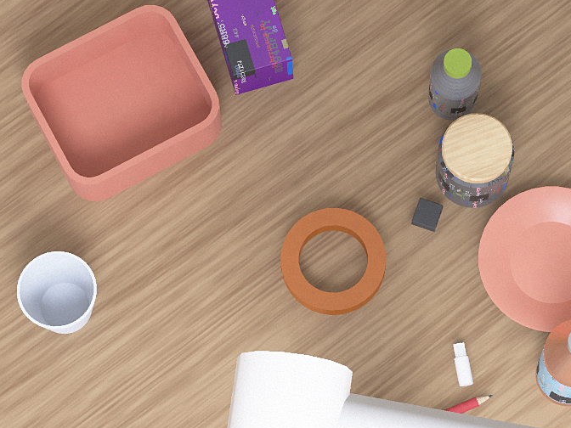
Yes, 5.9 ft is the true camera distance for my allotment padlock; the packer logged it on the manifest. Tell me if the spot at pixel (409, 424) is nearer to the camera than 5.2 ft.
Nope
